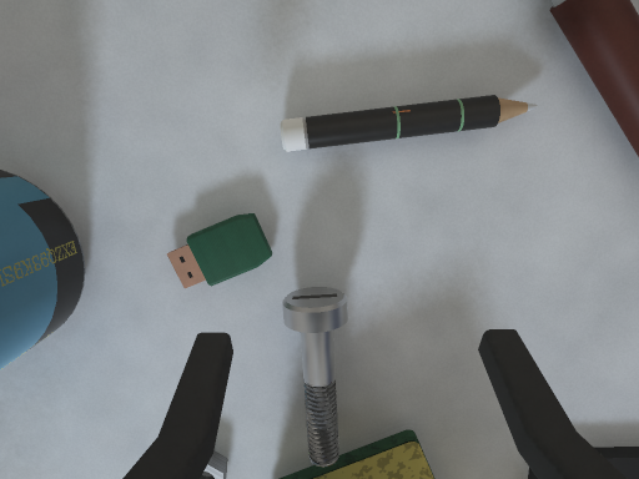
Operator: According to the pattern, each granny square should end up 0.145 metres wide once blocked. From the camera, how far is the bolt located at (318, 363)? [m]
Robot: 0.142 metres
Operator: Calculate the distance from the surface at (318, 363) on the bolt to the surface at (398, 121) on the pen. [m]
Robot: 0.086 metres
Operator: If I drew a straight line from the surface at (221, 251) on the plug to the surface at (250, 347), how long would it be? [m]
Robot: 0.042 metres
